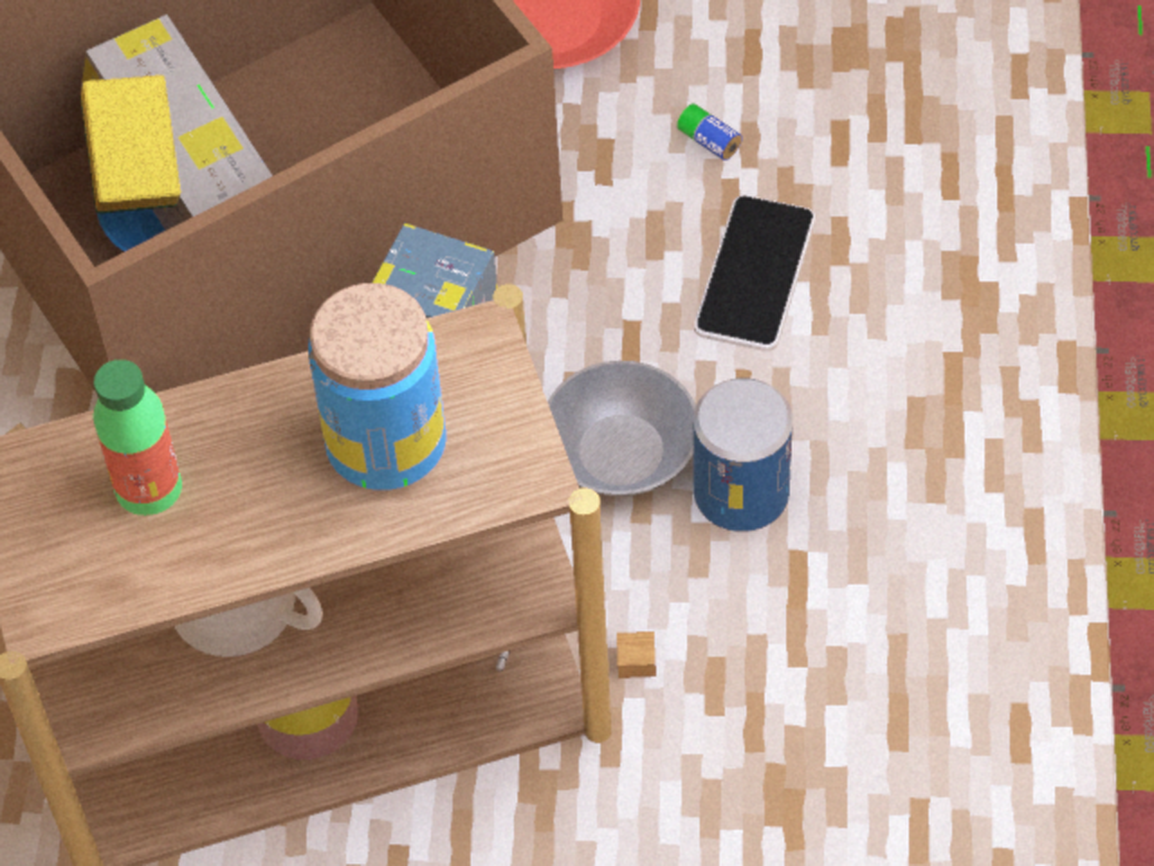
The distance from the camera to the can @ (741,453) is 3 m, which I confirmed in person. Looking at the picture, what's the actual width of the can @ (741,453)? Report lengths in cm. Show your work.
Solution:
Distance from the camera ≈ 300.0 cm, as given
Opposite edges: (695, 454), (790, 454)
Size in pixels = 790 - 695 = 95 px
Focal length ≈ 3110 px
Physical size = distance from the camera · size in pixels / focal length = 300.0 · 95 / 3110 = 9.2 cm
